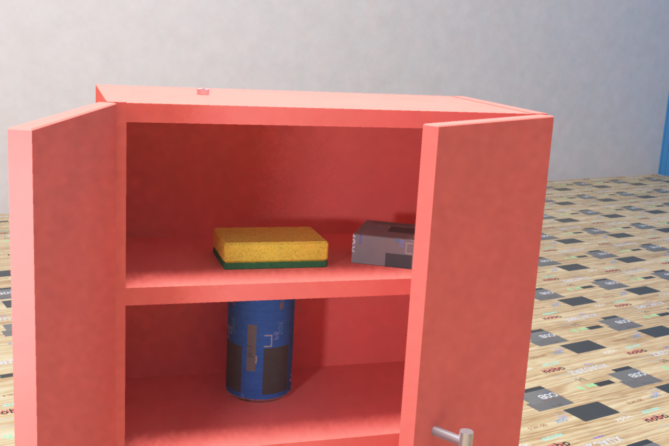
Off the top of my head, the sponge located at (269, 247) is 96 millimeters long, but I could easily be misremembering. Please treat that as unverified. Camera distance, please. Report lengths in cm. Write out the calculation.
True size ≈ 10.7 cm
Edges: (212, 249), (327, 246)
Size in pixels = √((327 − 212)² + (249 − 246)²) = 115 px
Focal length ≈ 900 px
Distance = focal length × true size ÷ size in pixels = 900 × 10.7 ÷ 115 = 83.7 cm
